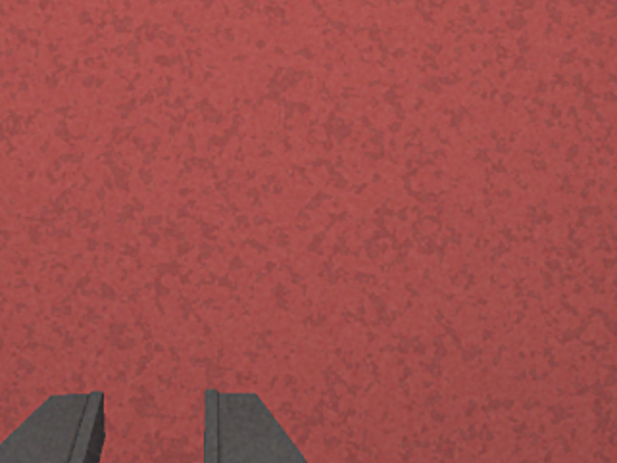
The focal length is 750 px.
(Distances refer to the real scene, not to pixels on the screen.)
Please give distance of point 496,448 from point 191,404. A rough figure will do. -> 7 centimetres.
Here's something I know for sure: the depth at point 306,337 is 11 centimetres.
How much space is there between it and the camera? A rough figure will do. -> 11 centimetres.
